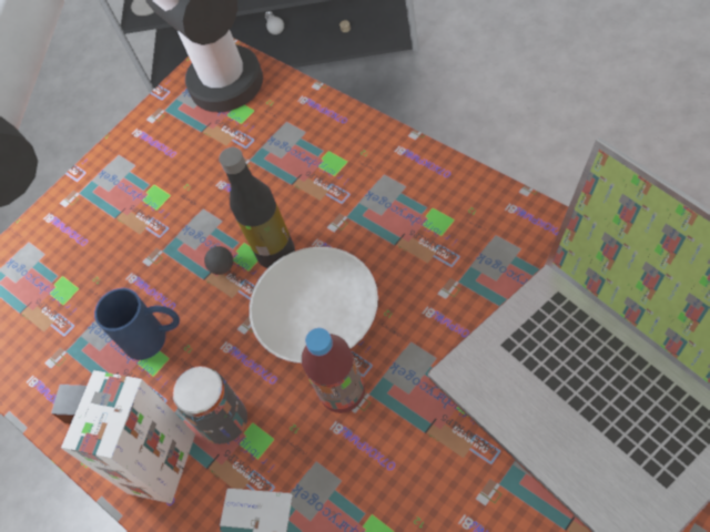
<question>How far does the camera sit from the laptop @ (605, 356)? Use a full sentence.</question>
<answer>In camera coordinates, the laptop @ (605, 356) has a depth of 106 cm.</answer>
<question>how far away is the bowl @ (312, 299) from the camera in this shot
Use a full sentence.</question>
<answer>The bowl @ (312, 299) is at a depth of 118 cm.</answer>
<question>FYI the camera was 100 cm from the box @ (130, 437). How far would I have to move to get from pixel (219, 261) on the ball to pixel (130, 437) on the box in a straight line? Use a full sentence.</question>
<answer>The vector from pixel (219, 261) on the ball to pixel (130, 437) on the box has a length of 35 cm.</answer>
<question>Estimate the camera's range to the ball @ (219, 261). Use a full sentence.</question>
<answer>The distance between the lens and the ball @ (219, 261) is 127 cm.</answer>
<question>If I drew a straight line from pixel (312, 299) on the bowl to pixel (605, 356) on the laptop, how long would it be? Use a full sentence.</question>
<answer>Measured point to point, pixel (312, 299) on the bowl and pixel (605, 356) on the laptop are 43 cm apart.</answer>
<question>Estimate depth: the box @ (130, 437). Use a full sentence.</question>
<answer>The box @ (130, 437) sits 100 cm from the camera.</answer>
